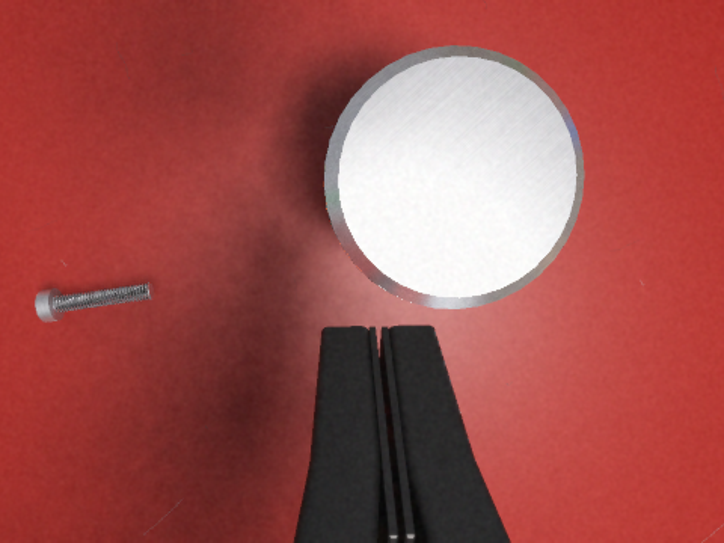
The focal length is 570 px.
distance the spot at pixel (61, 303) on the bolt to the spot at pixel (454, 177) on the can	19.2 centimetres
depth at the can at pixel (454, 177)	15.8 centimetres
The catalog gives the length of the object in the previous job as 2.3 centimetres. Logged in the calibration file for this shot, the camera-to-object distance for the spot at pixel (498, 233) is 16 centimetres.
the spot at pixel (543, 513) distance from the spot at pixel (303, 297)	16.1 centimetres
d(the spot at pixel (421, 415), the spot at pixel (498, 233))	8.2 centimetres
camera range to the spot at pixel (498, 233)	16 centimetres
